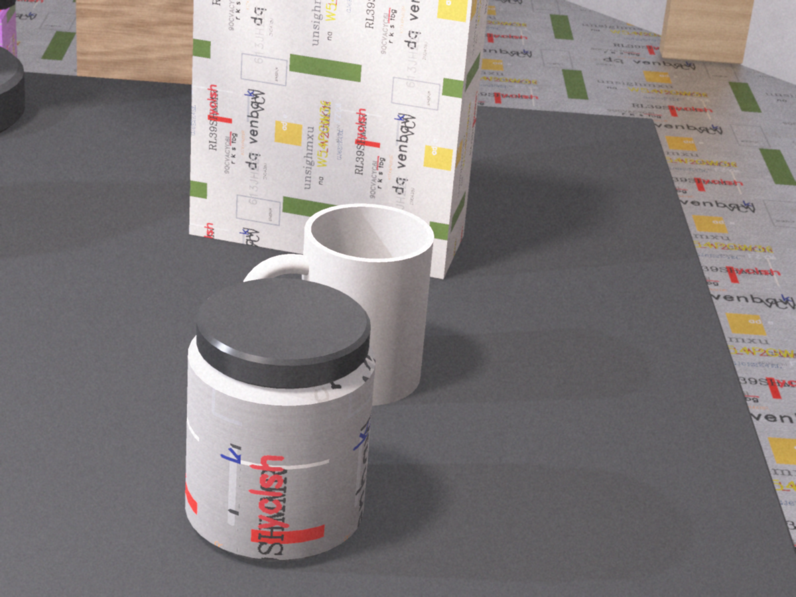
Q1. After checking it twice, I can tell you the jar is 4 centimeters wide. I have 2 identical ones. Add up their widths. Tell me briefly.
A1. Going by the figure you gave, it's 8 centimeters.

